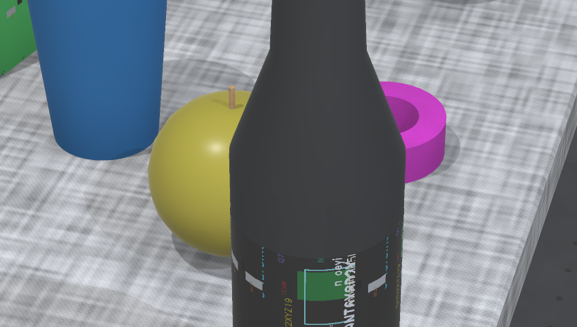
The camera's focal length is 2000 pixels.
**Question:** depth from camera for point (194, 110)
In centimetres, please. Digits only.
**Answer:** 83.3

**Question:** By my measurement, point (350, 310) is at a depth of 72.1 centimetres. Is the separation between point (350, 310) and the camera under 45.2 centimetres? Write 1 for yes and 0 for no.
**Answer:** 0

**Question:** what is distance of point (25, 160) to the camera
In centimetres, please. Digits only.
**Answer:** 96.6

